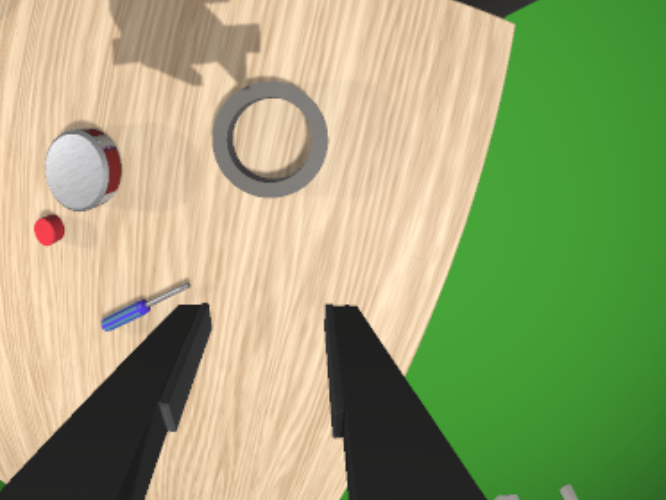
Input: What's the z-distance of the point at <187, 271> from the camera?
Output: Maybe 15 in.
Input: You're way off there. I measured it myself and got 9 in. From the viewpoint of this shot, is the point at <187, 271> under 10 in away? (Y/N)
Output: Y
